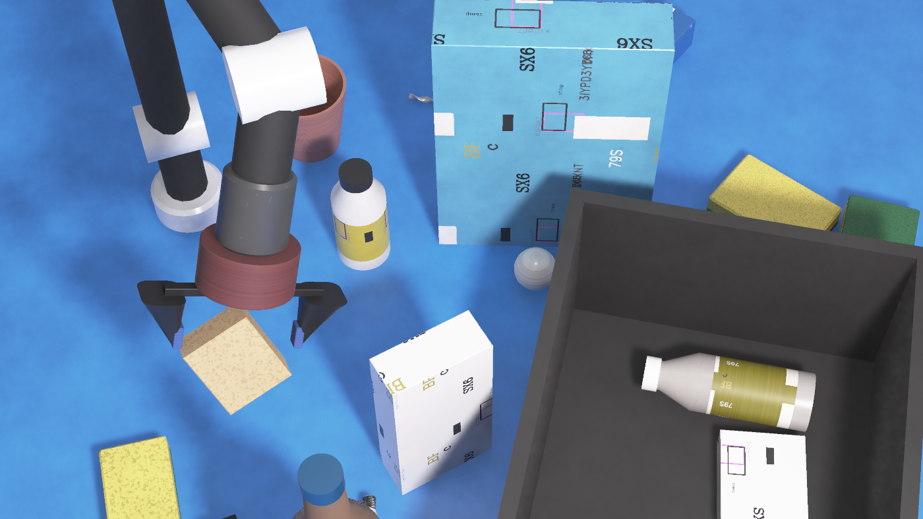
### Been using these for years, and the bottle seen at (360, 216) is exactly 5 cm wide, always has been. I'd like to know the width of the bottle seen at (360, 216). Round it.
I'll go with the given 5 cm.

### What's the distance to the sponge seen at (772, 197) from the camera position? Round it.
150 cm.

